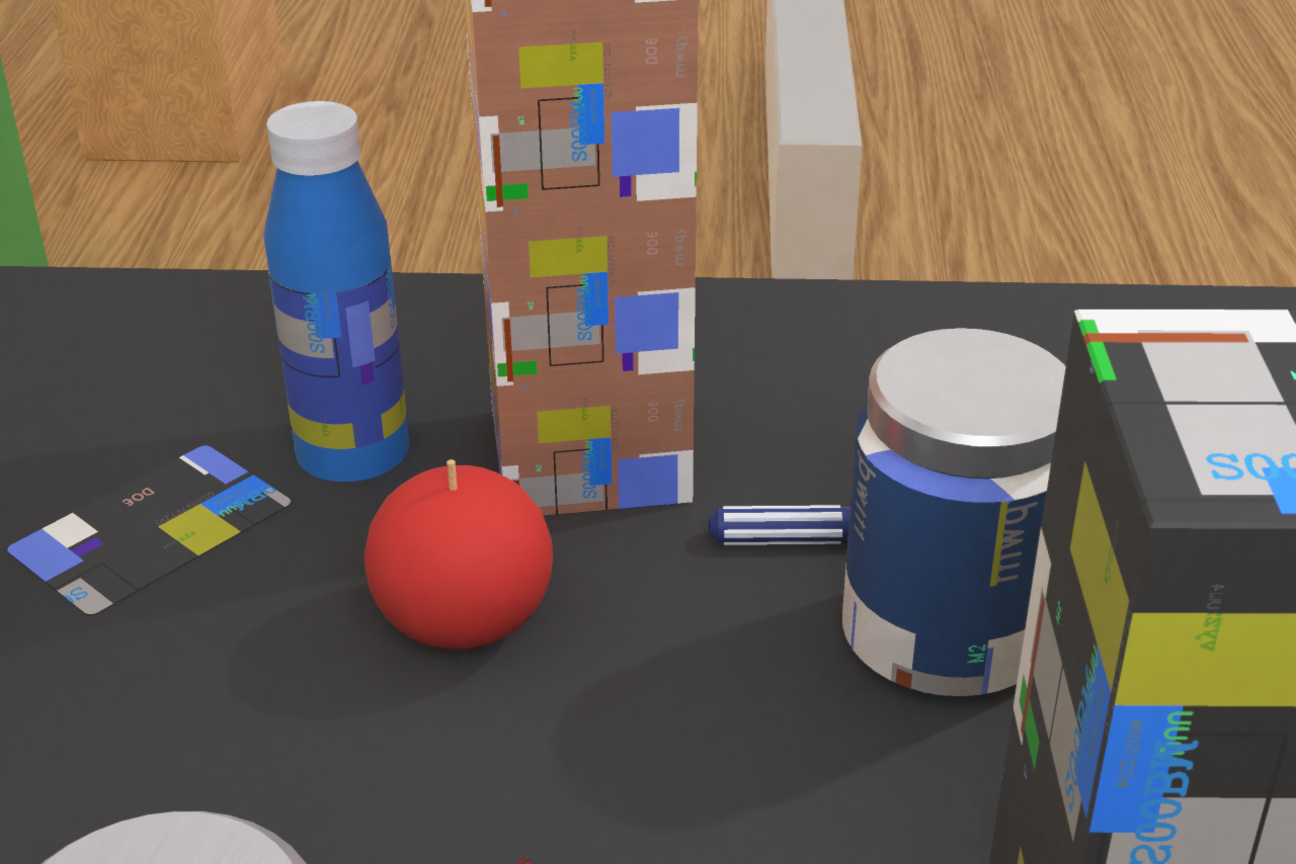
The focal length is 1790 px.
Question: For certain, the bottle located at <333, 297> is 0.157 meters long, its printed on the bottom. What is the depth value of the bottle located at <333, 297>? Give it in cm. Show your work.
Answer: Actual span = 15.7 cm (your figure)
Endpoints: (307, 103), (359, 479)
Span in the image = sqrt((359 - 307)^2 + (479 - 103)^2) = 380 px
Depth = focal length * actual span / span in the image = 1790 * 15.7 / 380 = 74.0 cm
